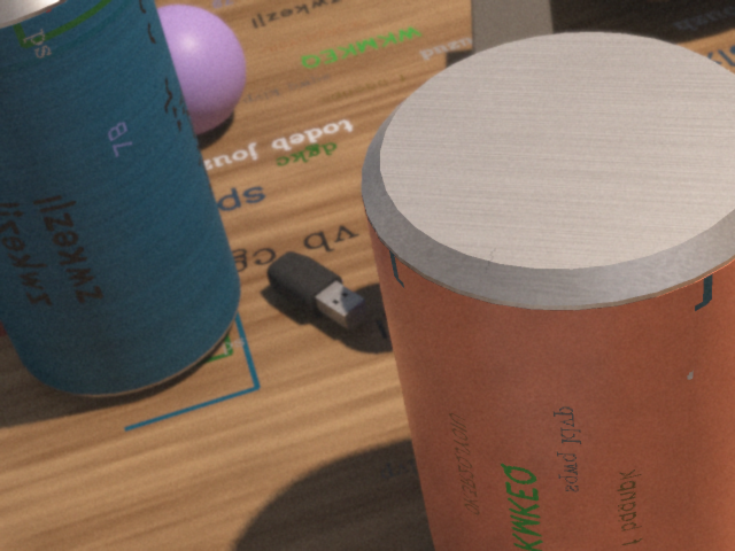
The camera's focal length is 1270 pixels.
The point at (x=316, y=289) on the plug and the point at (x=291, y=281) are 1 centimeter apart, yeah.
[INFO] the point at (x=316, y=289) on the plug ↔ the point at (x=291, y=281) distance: 1 centimeter
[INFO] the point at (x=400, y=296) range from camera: 25 centimeters
